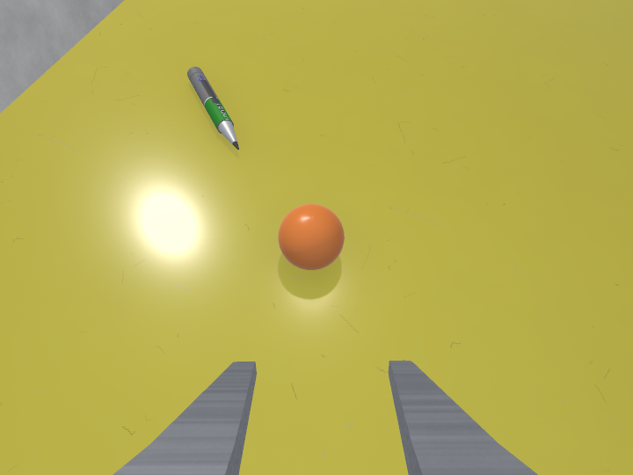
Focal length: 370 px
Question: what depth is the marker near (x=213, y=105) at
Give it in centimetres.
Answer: 29.6 cm

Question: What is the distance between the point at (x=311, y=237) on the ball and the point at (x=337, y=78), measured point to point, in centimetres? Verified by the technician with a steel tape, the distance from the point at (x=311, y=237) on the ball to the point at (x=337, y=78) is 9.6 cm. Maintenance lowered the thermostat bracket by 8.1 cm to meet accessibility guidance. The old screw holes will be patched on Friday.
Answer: 9.6 cm

